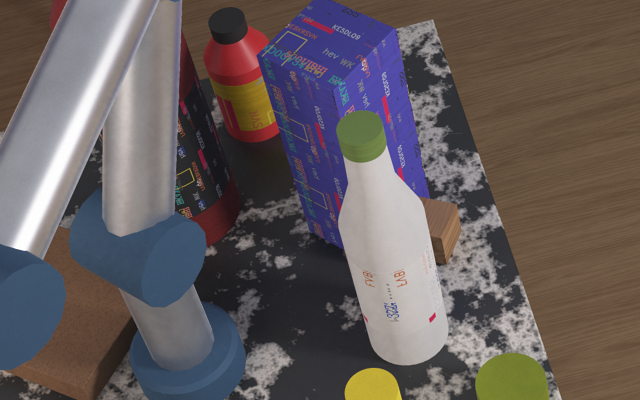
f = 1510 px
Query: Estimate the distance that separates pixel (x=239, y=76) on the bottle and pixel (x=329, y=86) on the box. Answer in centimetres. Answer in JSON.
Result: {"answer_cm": 21}
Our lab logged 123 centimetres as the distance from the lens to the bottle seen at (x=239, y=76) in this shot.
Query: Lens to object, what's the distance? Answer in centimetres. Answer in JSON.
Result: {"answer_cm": 123}
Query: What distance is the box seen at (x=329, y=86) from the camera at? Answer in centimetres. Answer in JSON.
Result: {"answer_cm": 103}
